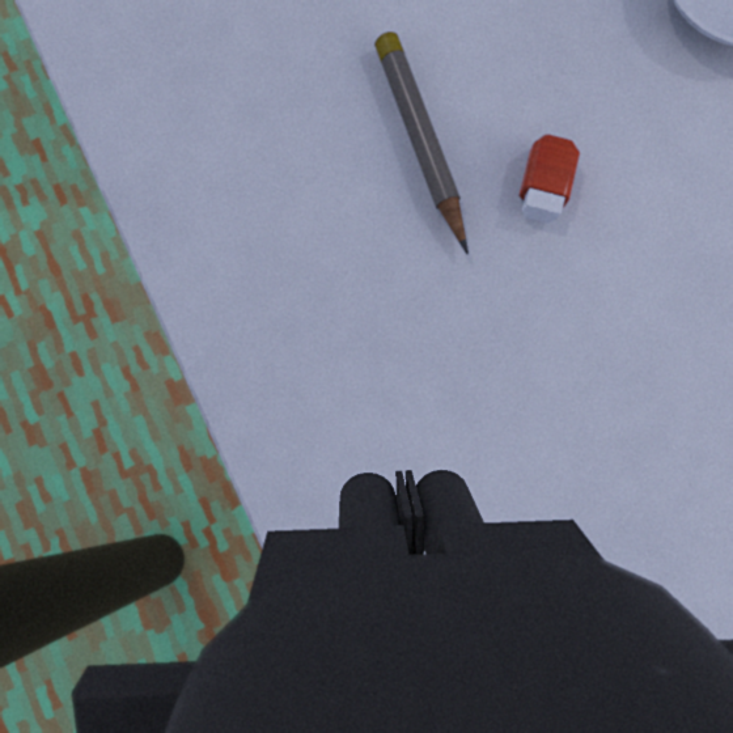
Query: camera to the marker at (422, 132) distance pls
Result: approx. 36.3 cm
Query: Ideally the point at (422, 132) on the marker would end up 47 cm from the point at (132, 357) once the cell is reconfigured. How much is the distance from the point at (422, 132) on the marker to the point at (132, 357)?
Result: approx. 99.2 cm
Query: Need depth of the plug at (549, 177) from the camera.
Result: approx. 35.7 cm
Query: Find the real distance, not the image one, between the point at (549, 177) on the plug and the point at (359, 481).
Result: approx. 26.1 cm
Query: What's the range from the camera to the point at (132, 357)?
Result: approx. 124 cm
